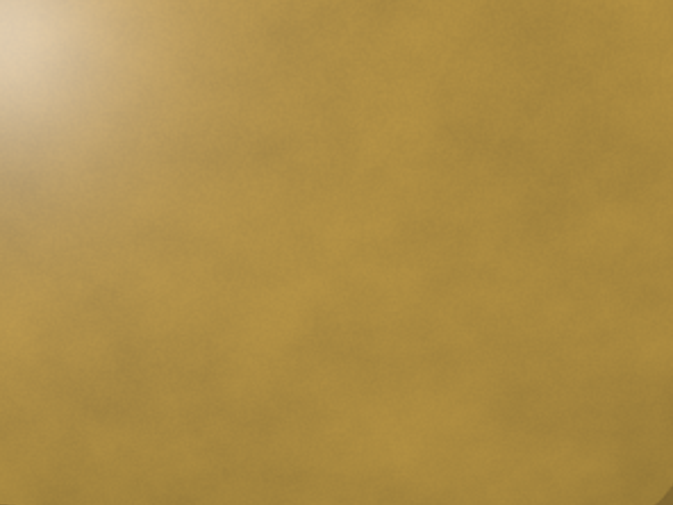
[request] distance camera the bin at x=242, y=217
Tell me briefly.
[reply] 27.1cm or so.
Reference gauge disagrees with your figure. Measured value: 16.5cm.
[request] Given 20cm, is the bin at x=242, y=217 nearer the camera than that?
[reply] yes
